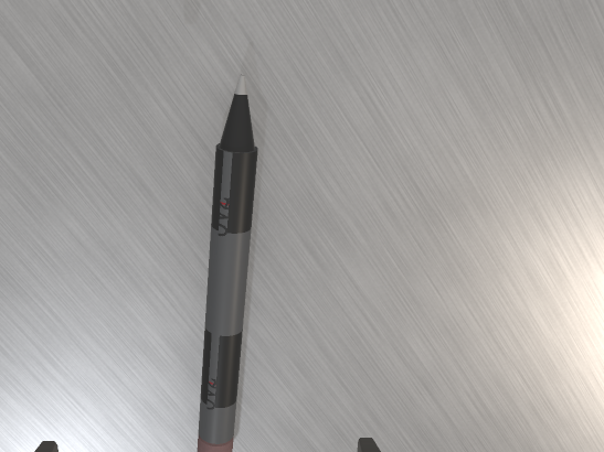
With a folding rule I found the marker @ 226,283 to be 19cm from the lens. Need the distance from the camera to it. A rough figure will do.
19cm.

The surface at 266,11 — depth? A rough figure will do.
18cm.

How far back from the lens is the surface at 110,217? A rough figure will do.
19cm.

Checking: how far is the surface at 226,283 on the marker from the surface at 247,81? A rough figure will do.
6cm.

